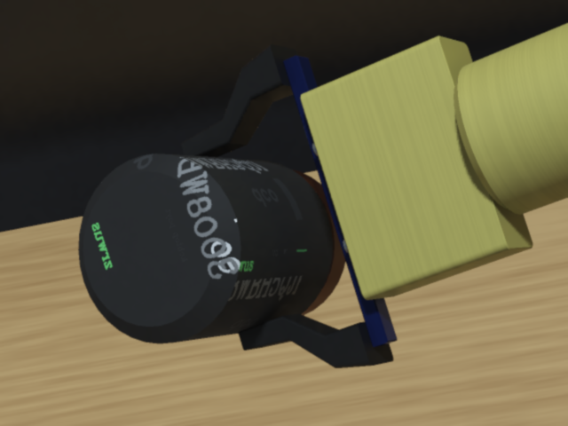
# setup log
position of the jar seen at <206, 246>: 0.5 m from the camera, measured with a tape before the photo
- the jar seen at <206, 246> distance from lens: 0.5 m.
